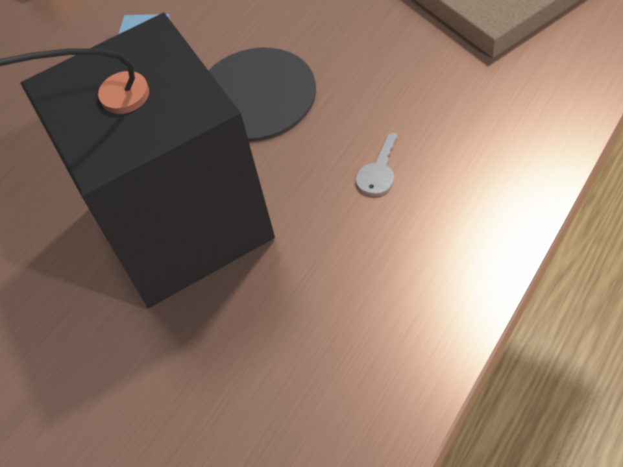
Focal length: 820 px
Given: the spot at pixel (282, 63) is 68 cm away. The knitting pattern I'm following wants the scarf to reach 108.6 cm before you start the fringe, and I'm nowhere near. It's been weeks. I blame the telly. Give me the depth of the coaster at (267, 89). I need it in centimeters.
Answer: 66.6
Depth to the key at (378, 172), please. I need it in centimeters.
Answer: 60.8
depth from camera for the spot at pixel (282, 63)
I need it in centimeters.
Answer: 68
